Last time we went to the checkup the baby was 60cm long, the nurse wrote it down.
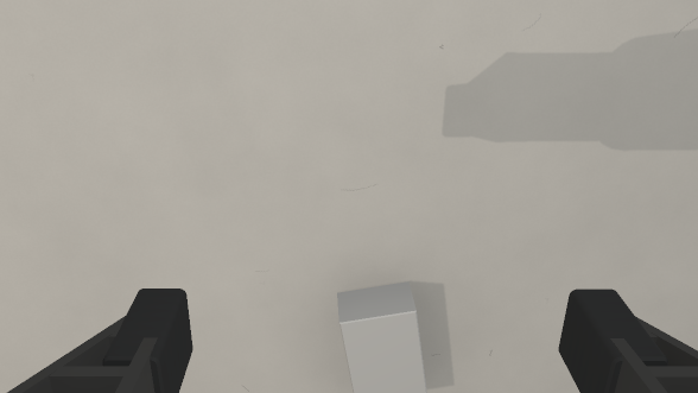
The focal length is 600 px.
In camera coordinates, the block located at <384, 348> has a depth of 27cm.
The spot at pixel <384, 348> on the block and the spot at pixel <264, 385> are 7.4cm apart.
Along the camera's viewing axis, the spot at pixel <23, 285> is 27.4cm out.
